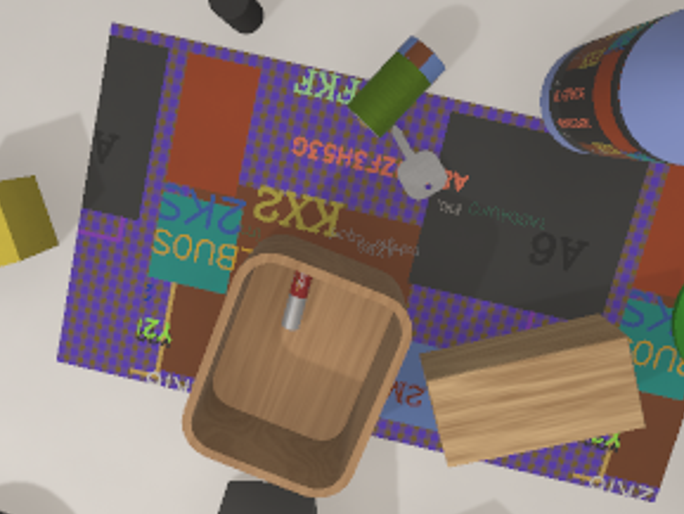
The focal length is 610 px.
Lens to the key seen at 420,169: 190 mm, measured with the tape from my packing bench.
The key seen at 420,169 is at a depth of 190 mm.
